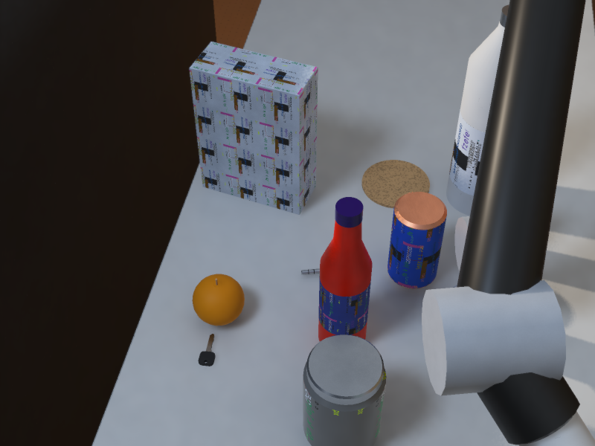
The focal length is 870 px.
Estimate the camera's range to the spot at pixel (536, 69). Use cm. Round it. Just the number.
64
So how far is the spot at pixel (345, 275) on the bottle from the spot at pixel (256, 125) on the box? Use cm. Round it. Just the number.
28
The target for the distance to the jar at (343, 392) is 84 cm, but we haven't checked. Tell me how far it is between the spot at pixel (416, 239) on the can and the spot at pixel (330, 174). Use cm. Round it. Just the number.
26
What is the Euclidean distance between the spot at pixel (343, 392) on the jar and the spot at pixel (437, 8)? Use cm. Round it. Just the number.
95
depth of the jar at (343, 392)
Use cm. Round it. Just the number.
89
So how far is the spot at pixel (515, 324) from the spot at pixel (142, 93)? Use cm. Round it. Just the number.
134
